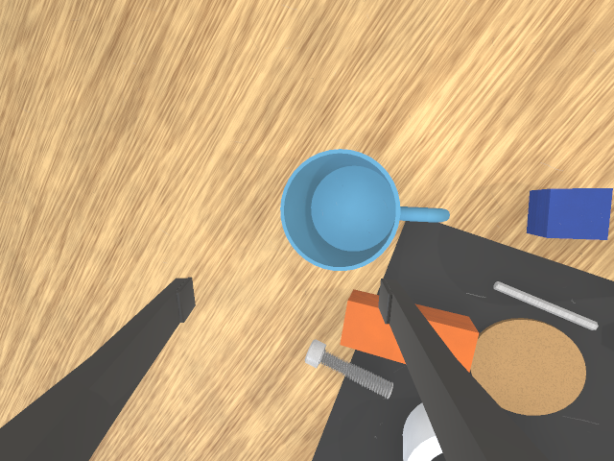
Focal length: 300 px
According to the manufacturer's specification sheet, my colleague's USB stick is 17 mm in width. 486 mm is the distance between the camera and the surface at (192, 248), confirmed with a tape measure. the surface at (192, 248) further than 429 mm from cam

Yes.

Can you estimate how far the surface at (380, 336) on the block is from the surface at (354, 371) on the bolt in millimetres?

About 79 mm.

